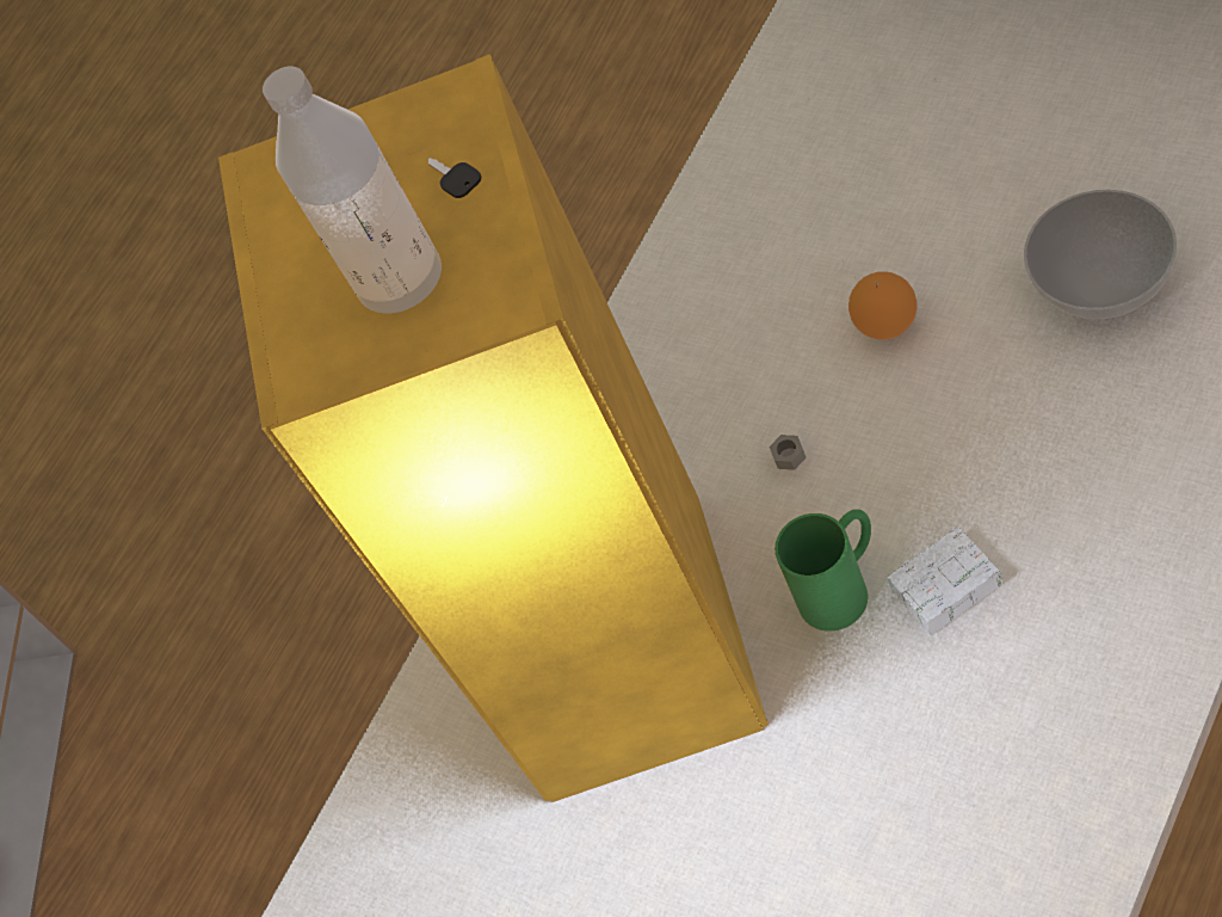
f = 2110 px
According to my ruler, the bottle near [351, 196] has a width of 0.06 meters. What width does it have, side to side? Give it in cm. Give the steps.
True span = 6.0 cm (your figure)
Answer: 6.0 cm
